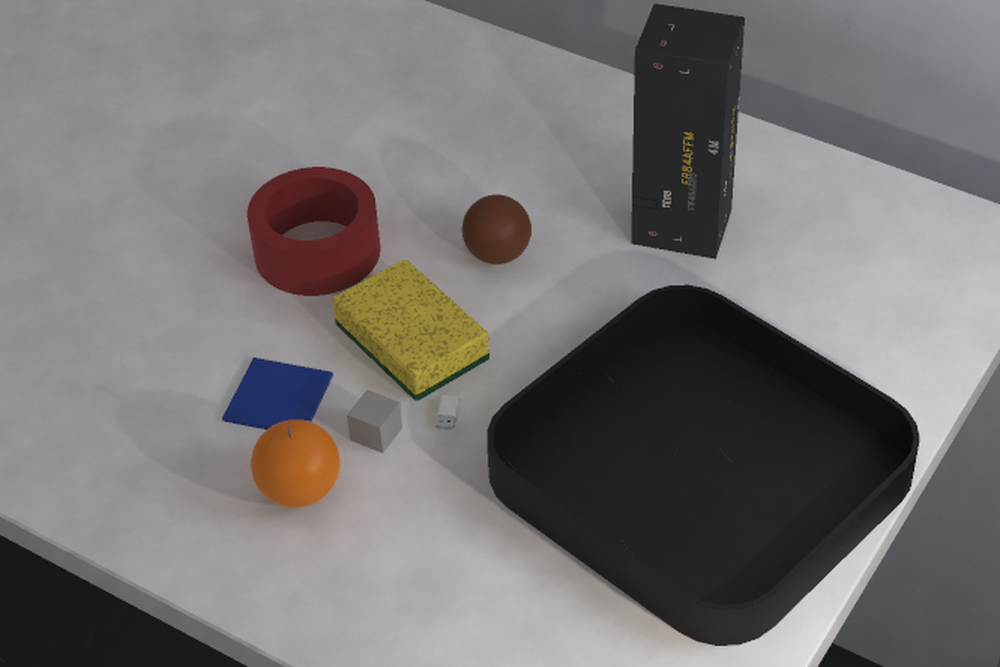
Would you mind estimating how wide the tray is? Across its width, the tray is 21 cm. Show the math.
Actual size = 21.0 cm (given)
So the width is 21.0 cm.
